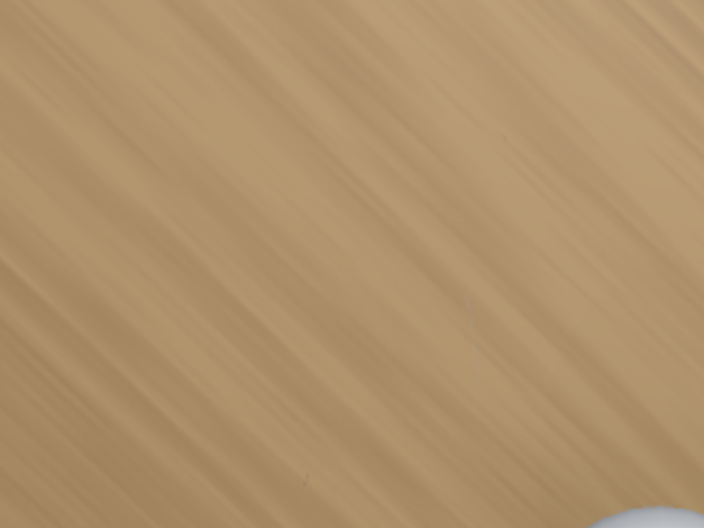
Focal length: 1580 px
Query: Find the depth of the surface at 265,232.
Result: 43.4 centimeters
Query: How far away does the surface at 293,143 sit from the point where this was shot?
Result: 43.1 centimeters
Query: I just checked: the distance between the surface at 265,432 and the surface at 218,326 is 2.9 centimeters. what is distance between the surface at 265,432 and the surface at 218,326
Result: 2.9 centimeters
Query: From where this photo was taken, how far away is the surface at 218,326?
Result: 40.3 centimeters
